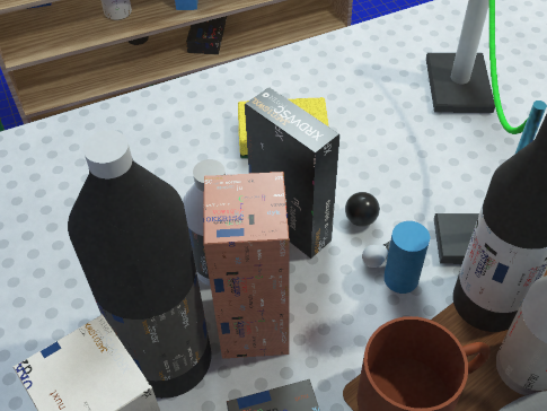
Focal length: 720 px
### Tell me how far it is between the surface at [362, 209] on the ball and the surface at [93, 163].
38.8 centimeters

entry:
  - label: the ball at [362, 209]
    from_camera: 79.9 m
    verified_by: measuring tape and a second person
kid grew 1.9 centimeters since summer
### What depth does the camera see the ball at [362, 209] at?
79.9 m can't be right. It looks like about 79.9 centimeters.

